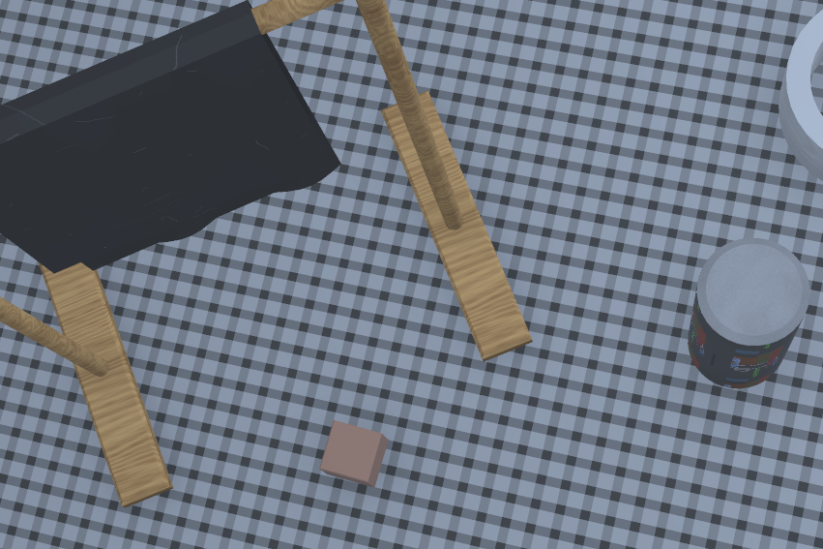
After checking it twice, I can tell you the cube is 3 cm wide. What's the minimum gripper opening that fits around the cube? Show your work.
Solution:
True span = 3.0 cm (given)
No estimate is needed, so the answer is 3.0 cm.
